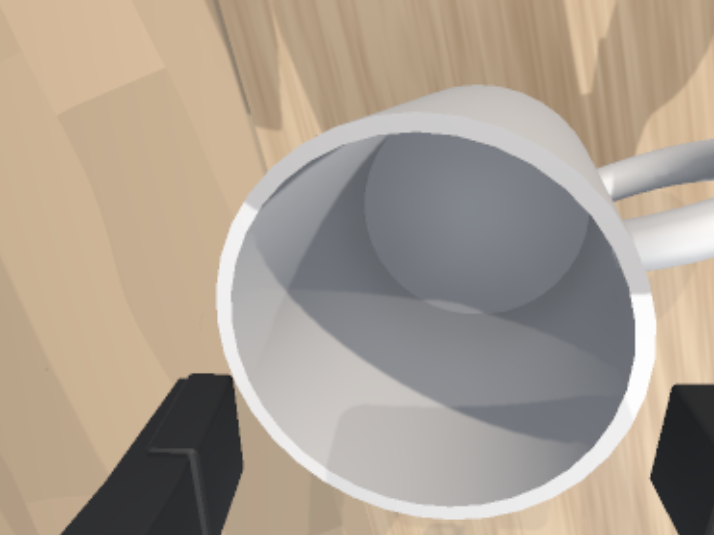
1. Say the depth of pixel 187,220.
Depth: 224 mm.
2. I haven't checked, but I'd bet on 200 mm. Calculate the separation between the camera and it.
The depth is 224 mm.
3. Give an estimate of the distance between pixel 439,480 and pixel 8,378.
About 236 mm apart.
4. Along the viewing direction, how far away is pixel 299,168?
It's roughly 98 mm from the lens.
